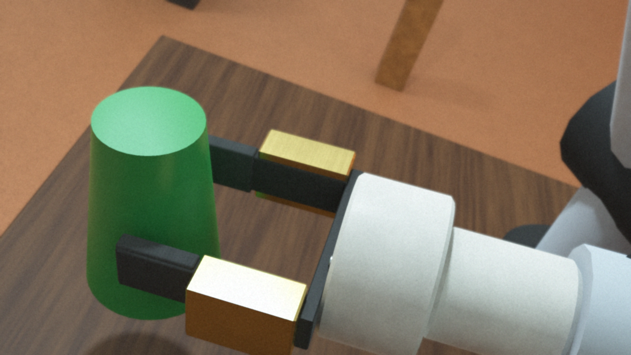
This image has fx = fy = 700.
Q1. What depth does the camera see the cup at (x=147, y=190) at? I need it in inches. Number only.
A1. 11

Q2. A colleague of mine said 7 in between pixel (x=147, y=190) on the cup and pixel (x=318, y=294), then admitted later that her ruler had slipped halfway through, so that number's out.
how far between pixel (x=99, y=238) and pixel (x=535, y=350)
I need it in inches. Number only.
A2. 7

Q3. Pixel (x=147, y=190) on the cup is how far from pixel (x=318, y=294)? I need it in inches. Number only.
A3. 3

